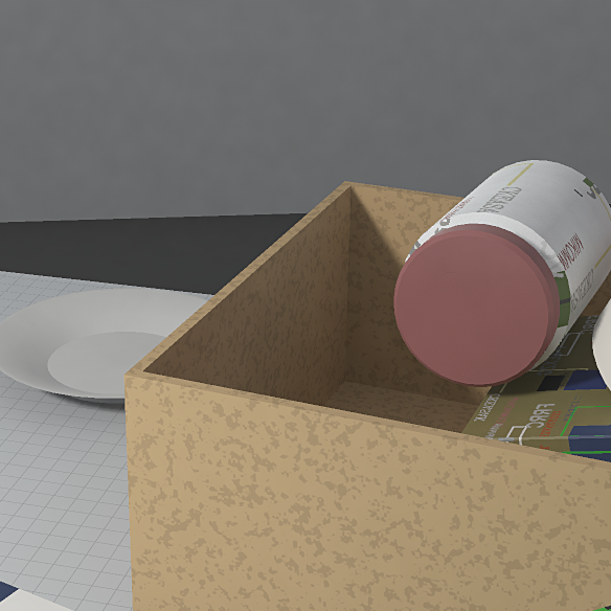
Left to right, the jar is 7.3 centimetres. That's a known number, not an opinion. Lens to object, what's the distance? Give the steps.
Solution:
Real size = 7.3 cm (from the question)
Edge pixels: (447, 213), (566, 332)
Size in the image = √((566 − 447)² + (332 − 213)²) = 168 px
Focal length ≈ 1560 px
Distance = focal length × real size / size in the image = 1560 × 7.3 / 168 = 67.8 cm
